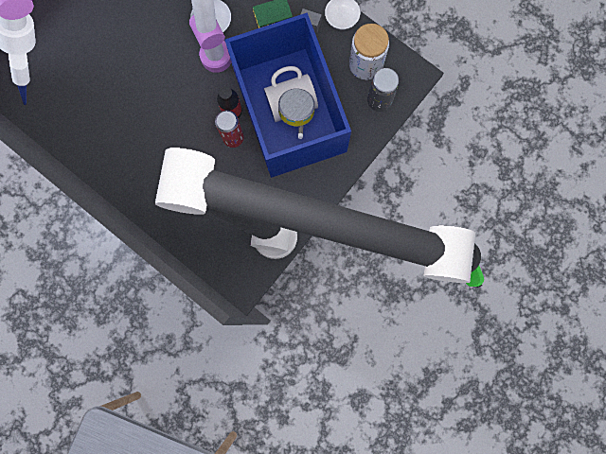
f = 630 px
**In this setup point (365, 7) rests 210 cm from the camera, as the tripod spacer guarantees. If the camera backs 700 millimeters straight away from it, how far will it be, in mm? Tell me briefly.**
It works out to 2800 millimeters.

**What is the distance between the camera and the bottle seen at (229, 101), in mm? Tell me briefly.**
The camera is 1227 millimeters from the bottle seen at (229, 101).

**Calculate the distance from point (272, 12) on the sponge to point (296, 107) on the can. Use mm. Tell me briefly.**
Straight line: 261 millimeters.

